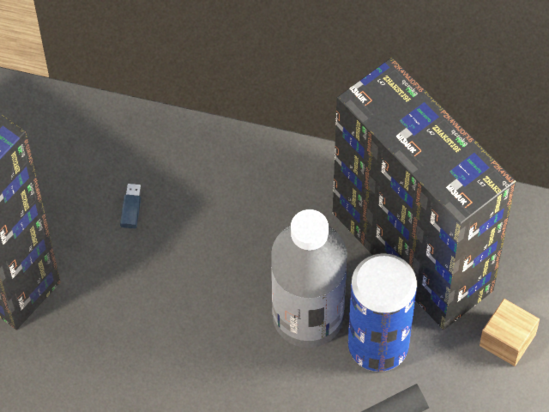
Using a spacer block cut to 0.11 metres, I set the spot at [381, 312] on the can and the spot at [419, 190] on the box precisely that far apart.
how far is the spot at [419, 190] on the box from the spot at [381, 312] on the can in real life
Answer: 0.11 metres
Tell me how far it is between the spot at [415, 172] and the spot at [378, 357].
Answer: 0.2 metres
